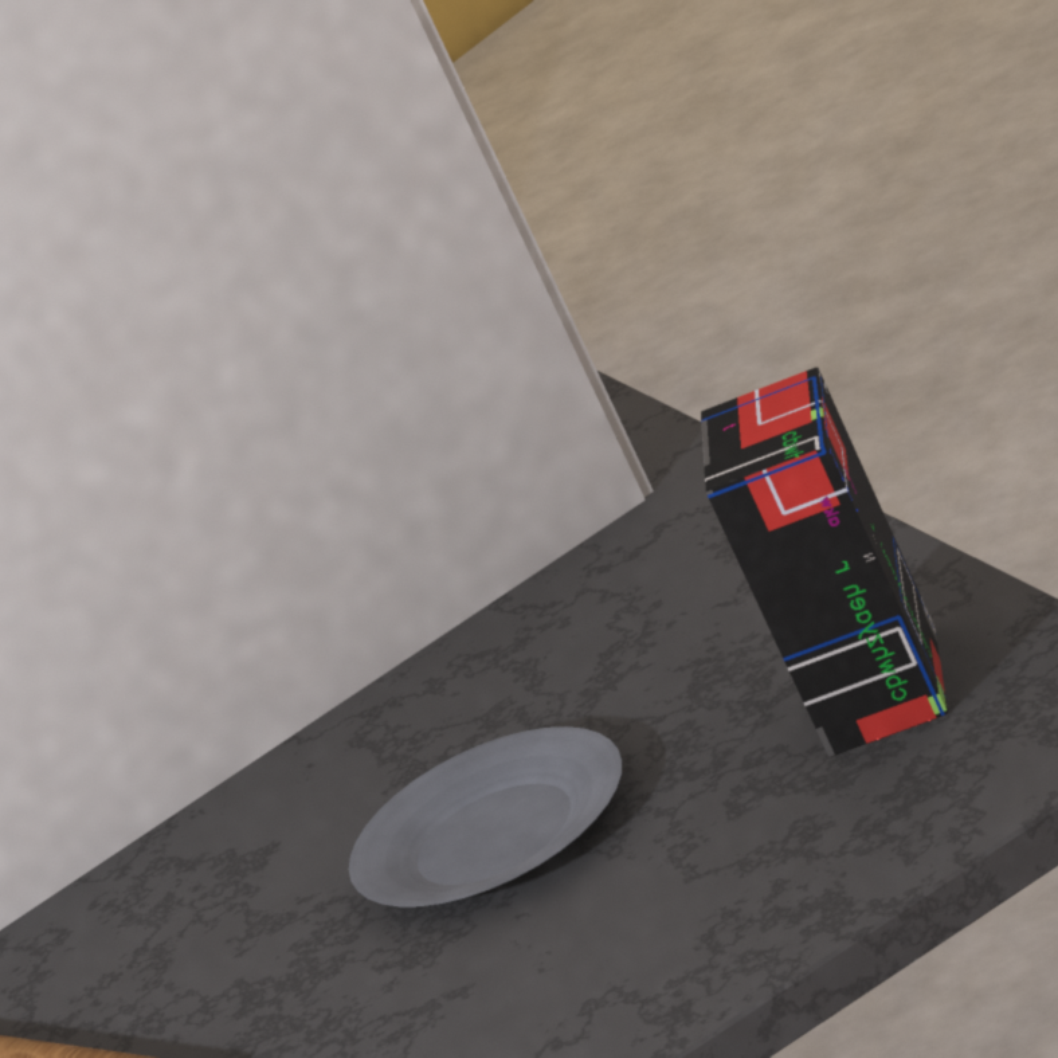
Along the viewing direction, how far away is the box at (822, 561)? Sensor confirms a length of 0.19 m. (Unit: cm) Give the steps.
True span = 19.0 cm (given)
Edge pixels: (746, 394), (897, 732)
Span in pixels = sqrt((897 - 746)^2 + (732 - 394)^2) = 370 px
Focal length ≈ 4970 px
Depth = focal length * true span / span in pixels = 4970 * 19.0 / 370 = 255.2 cm
